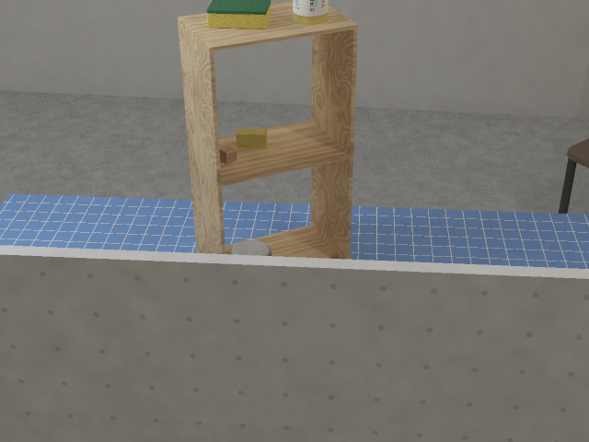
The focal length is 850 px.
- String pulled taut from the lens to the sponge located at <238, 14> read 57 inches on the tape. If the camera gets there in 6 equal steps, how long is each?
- 9.5 inches.
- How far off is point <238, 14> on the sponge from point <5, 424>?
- 29.6 inches.
